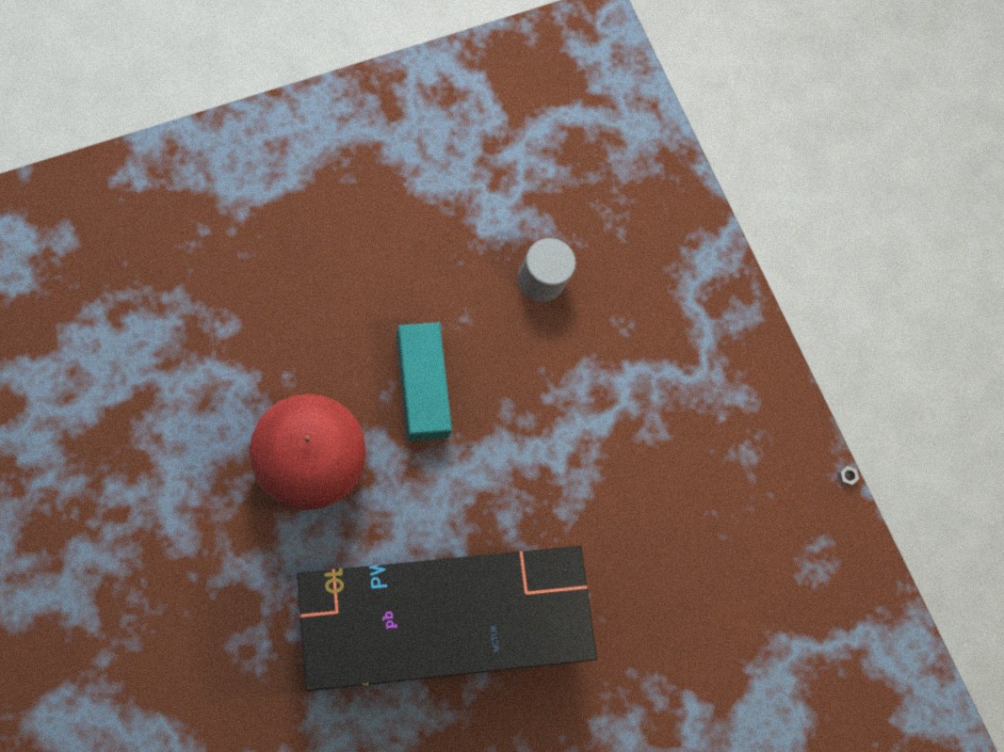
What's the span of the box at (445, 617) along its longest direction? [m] 0.191 m.
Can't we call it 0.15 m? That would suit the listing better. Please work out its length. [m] 0.191 m.
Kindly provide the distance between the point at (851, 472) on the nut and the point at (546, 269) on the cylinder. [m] 0.282 m.
